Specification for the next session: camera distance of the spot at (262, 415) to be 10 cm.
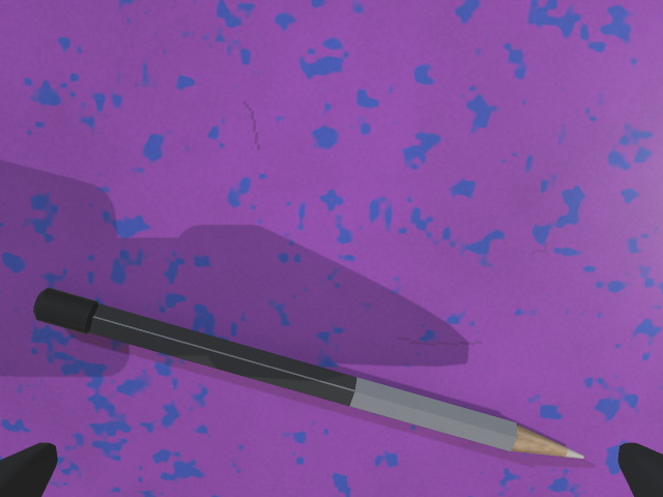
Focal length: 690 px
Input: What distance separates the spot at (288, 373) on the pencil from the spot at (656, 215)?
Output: 8 cm
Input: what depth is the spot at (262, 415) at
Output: 16 cm
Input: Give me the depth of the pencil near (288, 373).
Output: 15 cm
